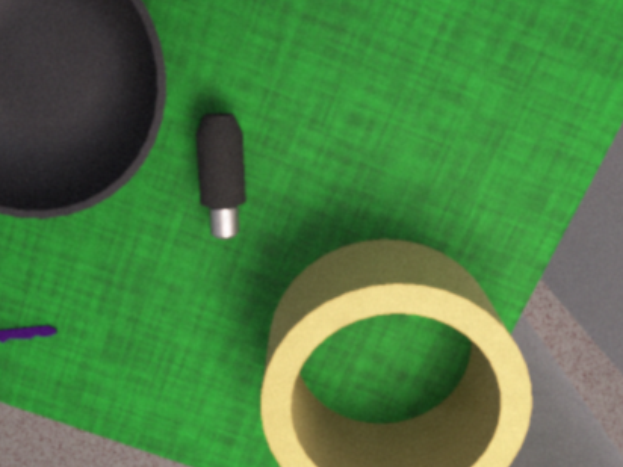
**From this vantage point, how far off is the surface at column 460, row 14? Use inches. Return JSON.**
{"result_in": 9.9}

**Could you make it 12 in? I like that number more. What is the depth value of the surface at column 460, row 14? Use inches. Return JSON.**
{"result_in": 9.9}

